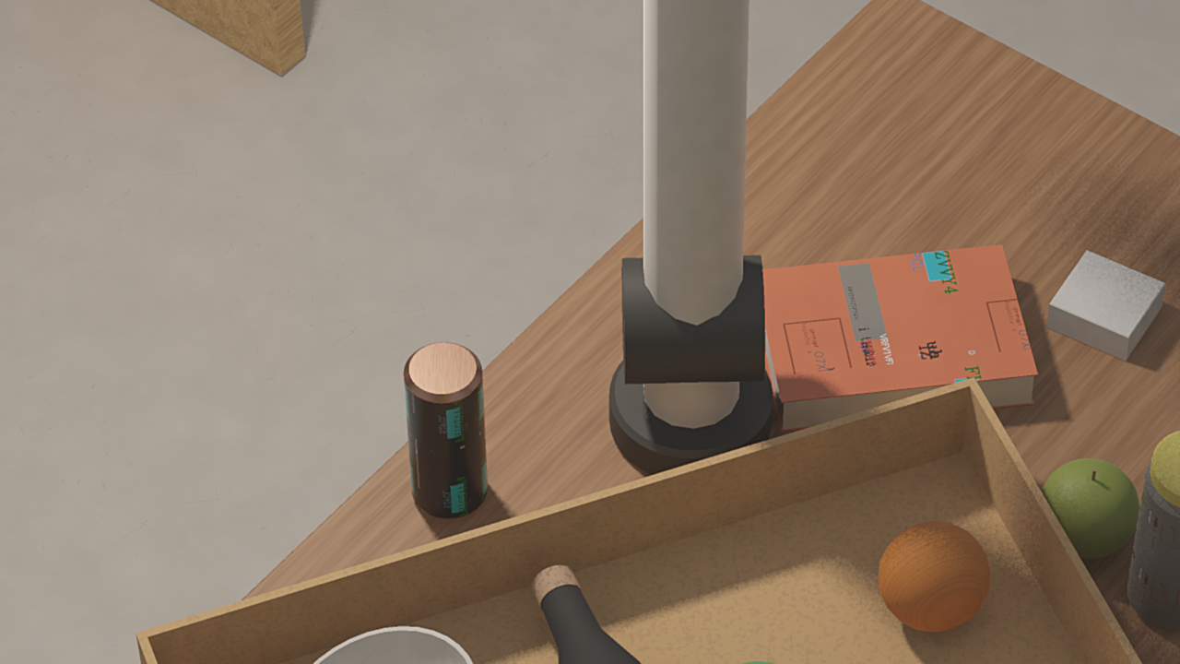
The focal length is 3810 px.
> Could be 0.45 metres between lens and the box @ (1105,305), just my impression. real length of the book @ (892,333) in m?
About 0.19 metres.
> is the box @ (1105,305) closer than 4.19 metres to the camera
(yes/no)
Yes.
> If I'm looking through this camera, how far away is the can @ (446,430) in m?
About 2.56 metres.
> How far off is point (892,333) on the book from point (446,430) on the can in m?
About 0.35 metres.
